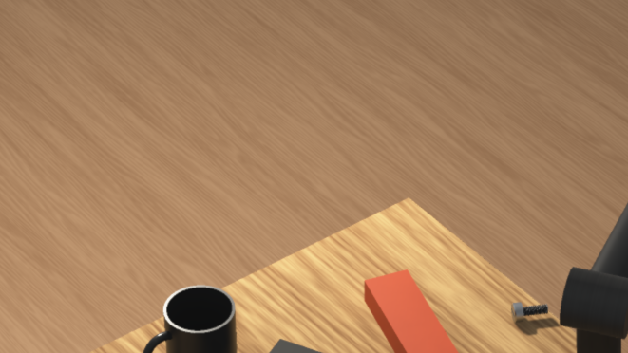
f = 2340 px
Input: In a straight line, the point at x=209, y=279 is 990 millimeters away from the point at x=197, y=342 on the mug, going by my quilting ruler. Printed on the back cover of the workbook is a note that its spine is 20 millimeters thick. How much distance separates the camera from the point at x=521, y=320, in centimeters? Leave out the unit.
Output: 208
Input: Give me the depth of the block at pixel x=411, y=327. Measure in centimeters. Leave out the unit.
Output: 205
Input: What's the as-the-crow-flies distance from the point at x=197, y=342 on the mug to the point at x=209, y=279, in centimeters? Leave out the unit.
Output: 99
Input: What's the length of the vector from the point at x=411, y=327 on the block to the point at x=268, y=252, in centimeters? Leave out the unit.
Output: 97
